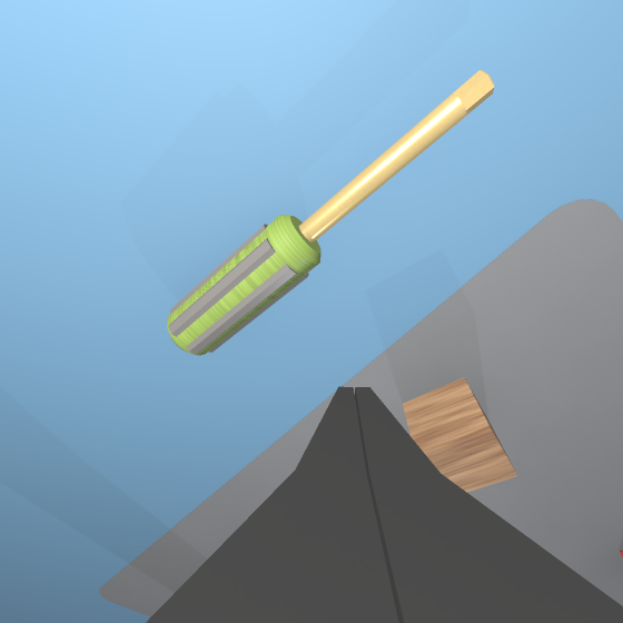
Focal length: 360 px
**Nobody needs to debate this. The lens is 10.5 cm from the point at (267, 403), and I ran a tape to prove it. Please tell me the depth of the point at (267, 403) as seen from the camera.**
10.5 cm.

